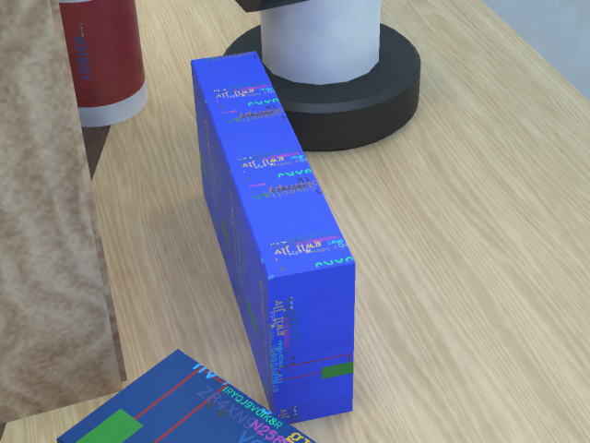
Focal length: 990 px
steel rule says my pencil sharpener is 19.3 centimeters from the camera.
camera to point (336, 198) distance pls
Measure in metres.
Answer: roughly 0.581m
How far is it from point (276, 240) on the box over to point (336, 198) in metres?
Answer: roughly 0.178m
